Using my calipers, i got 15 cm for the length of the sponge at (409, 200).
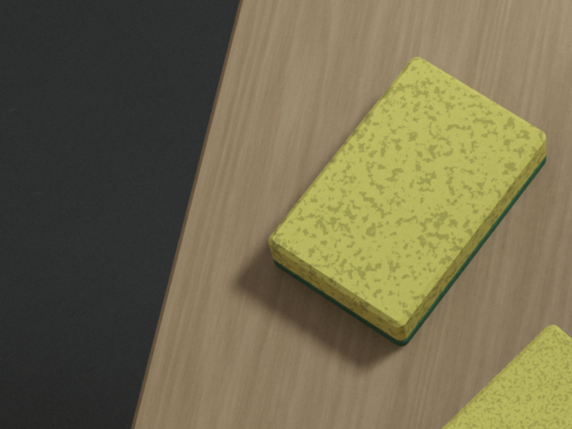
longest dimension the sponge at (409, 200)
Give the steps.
Physical span ≈ 15.0 cm (from the question)
So the length is 15.0 cm.
